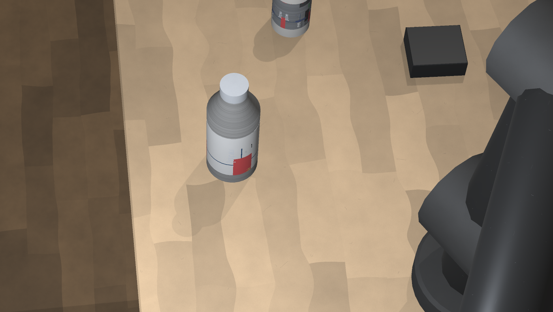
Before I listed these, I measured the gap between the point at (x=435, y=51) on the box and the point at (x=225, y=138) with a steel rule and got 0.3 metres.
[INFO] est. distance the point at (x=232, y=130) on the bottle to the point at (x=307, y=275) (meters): 0.17
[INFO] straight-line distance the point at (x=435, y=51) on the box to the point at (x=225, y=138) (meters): 0.3
